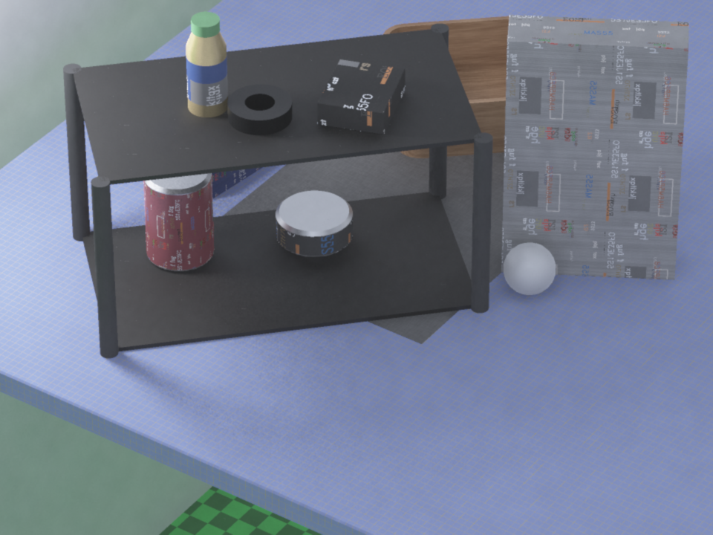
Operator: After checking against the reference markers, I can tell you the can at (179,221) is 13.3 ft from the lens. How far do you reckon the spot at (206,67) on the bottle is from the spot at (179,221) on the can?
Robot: ~0.7 ft
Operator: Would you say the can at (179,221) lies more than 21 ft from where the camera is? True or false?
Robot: False
